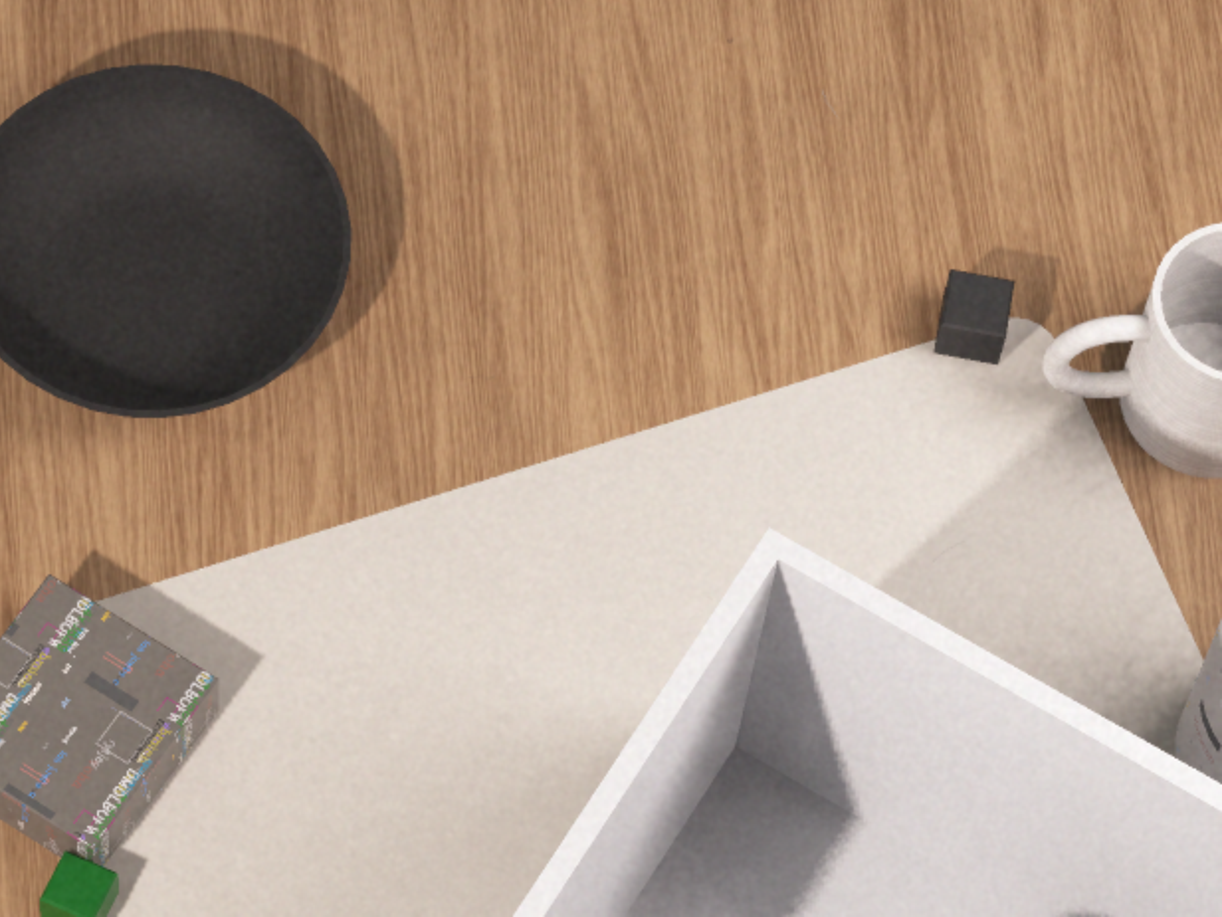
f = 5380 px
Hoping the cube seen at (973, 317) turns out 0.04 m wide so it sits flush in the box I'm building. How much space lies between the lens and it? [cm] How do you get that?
Real span ≈ 2.5 cm
Edge pixels: (942, 311), (1006, 322)
Span in pixels = √((1006 − 942)² + (322 − 311)²) = 65 px
Distance = focal length × real span / span in pixels = 5380 × 2.5 / 65 = 206.9 cm
